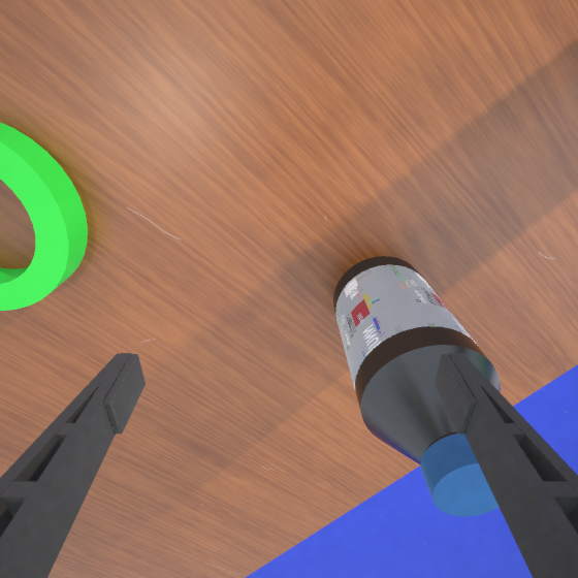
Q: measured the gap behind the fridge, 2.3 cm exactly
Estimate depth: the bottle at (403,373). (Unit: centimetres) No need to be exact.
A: It's 16 cm away.
